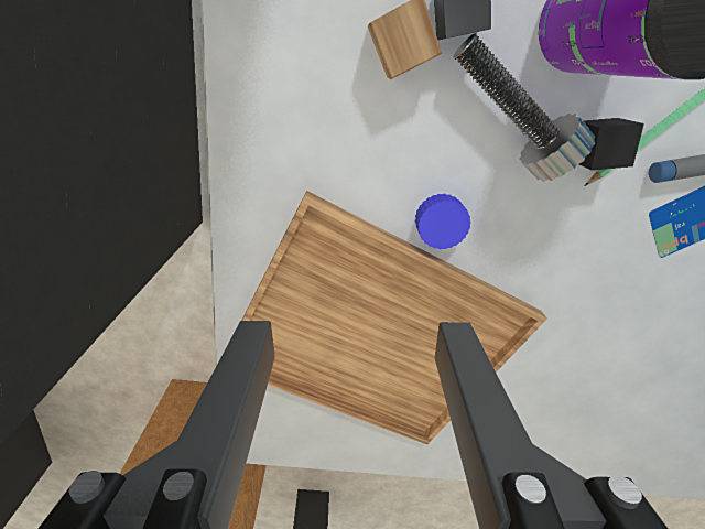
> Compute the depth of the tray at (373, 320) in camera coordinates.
39.5 centimetres
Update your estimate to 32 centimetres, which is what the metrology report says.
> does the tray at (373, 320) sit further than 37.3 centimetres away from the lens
no
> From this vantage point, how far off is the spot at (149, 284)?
103.3 centimetres
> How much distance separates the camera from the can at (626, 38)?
15.6 centimetres
